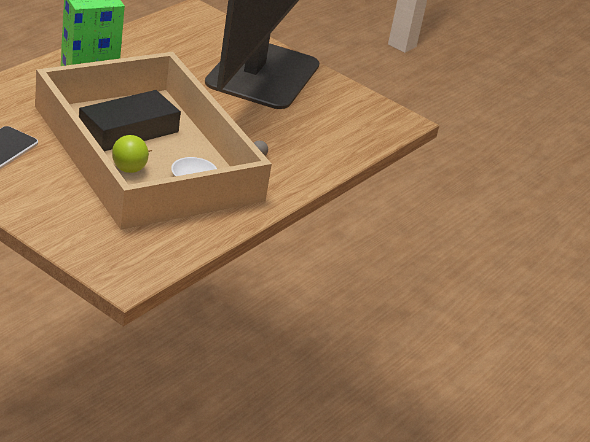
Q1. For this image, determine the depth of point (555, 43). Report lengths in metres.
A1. About 4.66 m

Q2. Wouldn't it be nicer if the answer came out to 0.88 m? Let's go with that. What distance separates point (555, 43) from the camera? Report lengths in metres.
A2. About 4.66 m

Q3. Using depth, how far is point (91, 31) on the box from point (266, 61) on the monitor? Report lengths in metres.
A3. About 0.37 m

